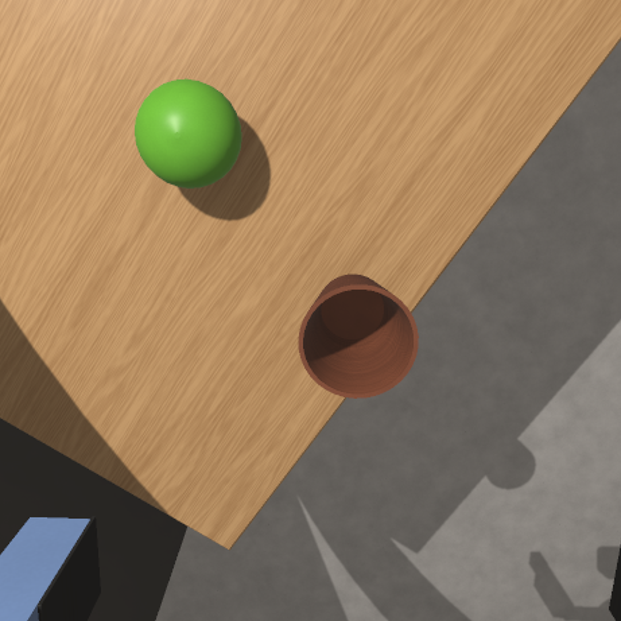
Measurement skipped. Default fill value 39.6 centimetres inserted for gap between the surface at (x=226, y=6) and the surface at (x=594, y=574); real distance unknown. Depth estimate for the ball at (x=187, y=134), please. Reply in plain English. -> It's 36.3 centimetres away.
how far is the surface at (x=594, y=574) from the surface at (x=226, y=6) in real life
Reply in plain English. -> My estimate is 162.9 centimetres.
